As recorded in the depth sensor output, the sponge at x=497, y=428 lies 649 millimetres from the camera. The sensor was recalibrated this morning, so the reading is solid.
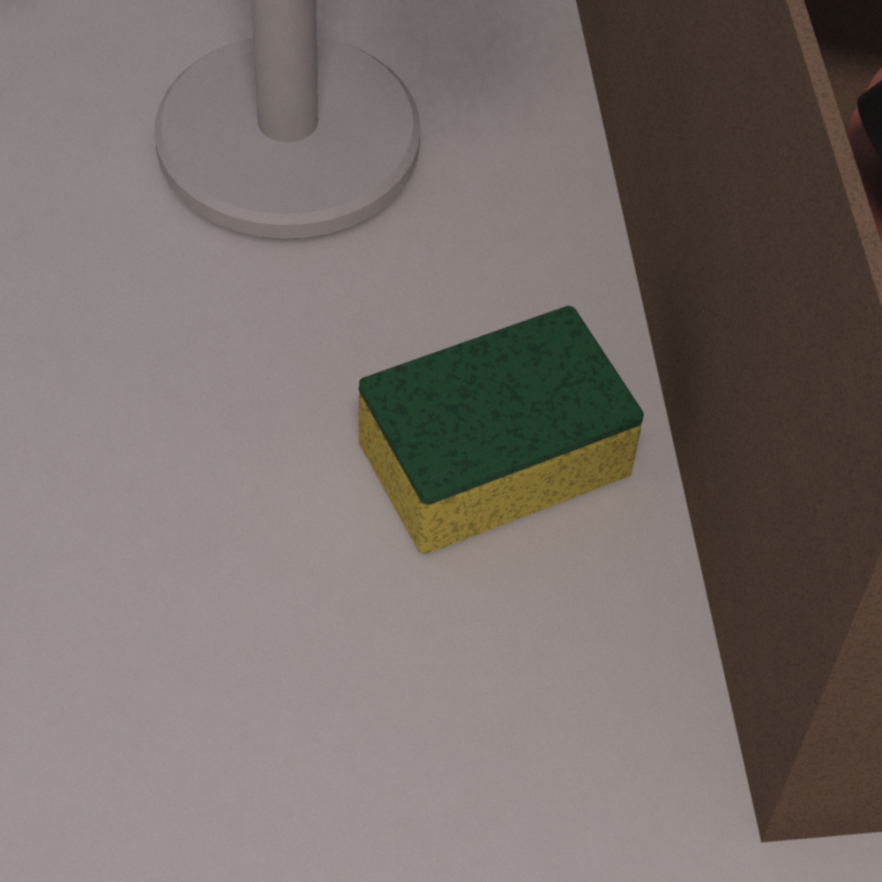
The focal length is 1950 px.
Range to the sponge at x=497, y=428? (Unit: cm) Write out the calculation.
Depth ≈ 64.9 cm (as stated)
So the depth is 64.9 cm.
